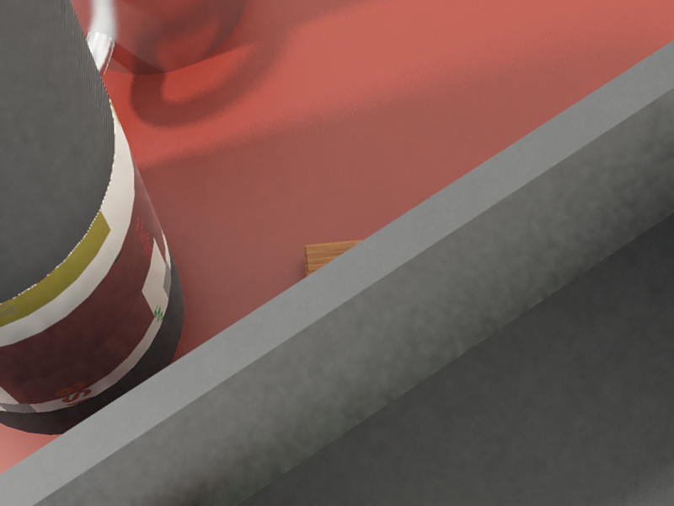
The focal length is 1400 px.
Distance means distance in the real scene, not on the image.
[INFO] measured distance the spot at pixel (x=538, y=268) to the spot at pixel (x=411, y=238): 11.9cm
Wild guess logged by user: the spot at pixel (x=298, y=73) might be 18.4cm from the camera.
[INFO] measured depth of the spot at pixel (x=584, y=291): 49.4cm
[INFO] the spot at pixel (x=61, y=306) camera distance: 36.1cm
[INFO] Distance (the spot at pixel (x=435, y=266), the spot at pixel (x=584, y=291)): 16.2cm
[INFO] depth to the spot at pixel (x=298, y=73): 52.3cm
